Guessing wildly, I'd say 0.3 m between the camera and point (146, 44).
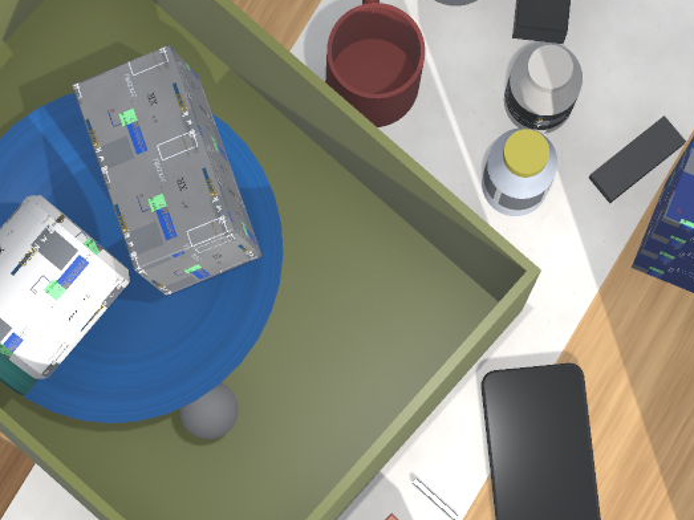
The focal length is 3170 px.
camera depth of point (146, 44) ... 2.21 m
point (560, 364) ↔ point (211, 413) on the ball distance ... 0.24 m
